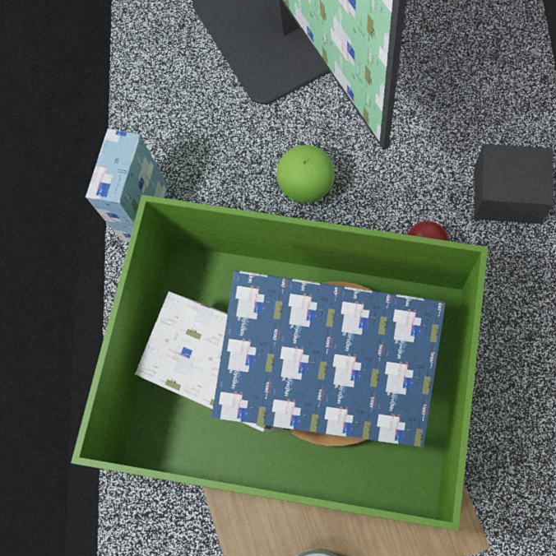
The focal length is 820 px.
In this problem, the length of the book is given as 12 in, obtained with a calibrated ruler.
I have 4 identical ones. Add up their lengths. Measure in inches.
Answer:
48 in.
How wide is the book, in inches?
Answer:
8 in.
